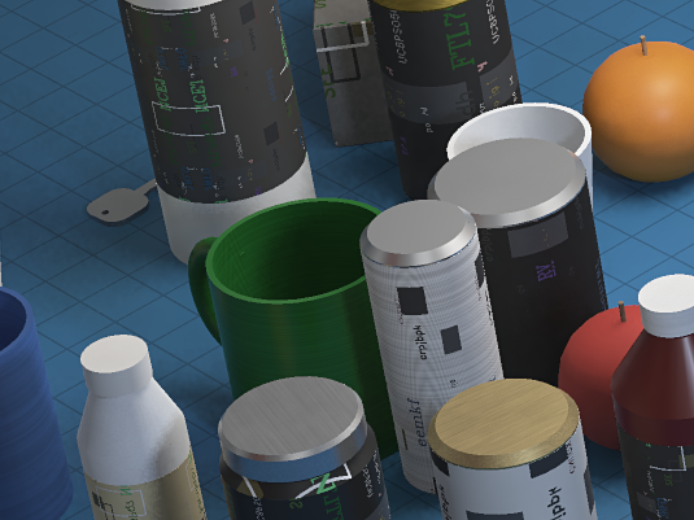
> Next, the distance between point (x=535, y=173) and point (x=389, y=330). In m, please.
Around 0.12 metres.
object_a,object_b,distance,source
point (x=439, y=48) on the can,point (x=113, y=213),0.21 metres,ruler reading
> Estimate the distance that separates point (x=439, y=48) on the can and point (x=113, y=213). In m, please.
0.21 metres.
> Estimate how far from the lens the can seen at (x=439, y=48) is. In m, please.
Around 2.91 metres.
